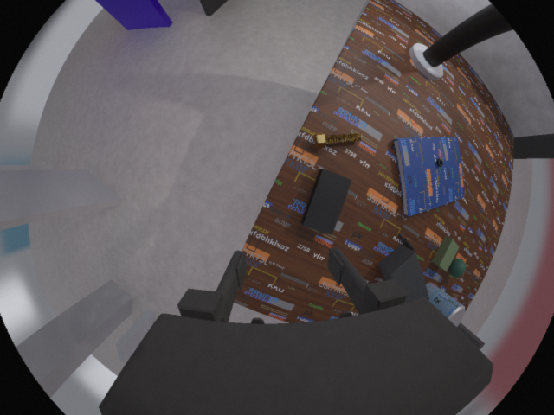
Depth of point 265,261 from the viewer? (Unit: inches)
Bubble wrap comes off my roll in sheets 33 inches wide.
10.4 inches
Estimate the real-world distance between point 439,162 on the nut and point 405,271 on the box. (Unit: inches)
7.7 inches
